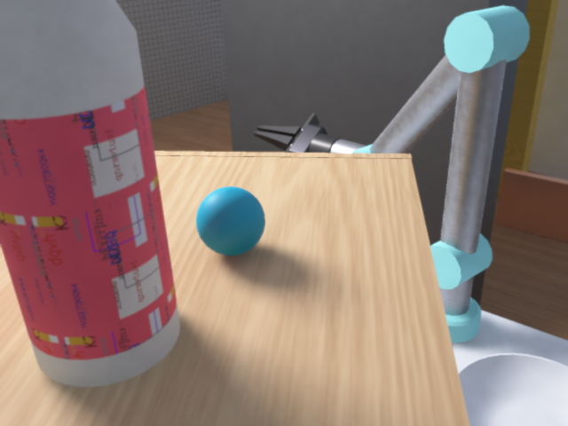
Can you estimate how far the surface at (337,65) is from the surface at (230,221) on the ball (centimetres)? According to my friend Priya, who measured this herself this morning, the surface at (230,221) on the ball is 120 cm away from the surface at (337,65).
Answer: 120
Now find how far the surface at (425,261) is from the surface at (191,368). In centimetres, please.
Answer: 14.4
